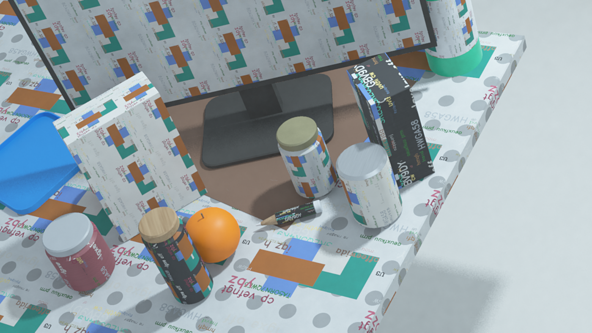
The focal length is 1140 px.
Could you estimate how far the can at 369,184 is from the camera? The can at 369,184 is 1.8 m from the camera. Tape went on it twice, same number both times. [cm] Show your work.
Distance = 180.0 cm, as given
No estimate is needed, so the answer is 180.0 cm.
